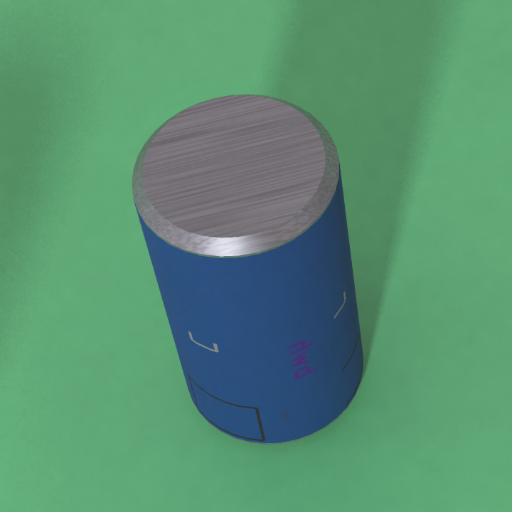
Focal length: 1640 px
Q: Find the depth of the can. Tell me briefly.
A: Relative to the camera, the can sits at a depth of 50.2 centimetres.
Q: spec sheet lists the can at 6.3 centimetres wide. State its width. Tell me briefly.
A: The true width of the can is 6.3 centimetres.
